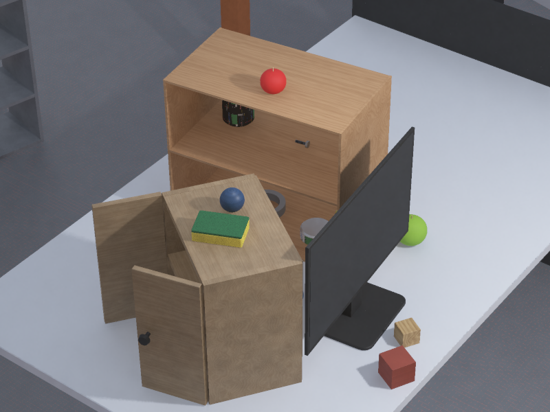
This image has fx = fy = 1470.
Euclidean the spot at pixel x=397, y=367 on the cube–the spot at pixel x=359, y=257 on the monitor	0.28 m.
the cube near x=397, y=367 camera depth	3.37 m.
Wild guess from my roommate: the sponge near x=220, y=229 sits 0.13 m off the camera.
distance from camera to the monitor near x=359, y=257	3.47 m.
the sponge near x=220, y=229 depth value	3.25 m.
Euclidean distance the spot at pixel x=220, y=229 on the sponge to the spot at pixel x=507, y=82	1.48 m.
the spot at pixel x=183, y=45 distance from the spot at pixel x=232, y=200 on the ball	2.6 m.
